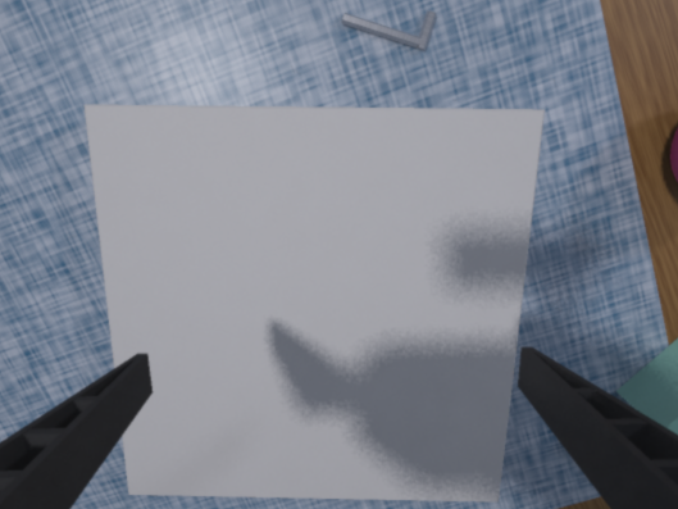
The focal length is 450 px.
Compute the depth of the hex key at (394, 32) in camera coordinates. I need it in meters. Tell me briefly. Estimated at 0.202 m.
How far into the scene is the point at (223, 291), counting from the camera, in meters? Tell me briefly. Around 0.208 m.
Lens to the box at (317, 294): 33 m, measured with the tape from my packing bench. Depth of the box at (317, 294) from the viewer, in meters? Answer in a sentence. I think there's been a mix-up: it looks like 0.208 m, not 33 m.
